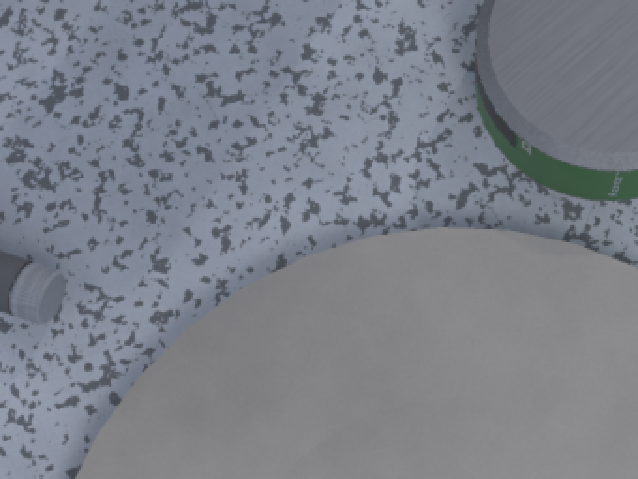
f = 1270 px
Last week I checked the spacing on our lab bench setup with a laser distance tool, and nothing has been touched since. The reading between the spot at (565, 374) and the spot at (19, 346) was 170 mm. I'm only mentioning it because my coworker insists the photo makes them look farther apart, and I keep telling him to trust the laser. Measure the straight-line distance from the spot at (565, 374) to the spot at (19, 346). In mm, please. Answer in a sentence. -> It comes to 170 mm.
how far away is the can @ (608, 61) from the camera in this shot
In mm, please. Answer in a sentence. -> The depth is 375 mm.
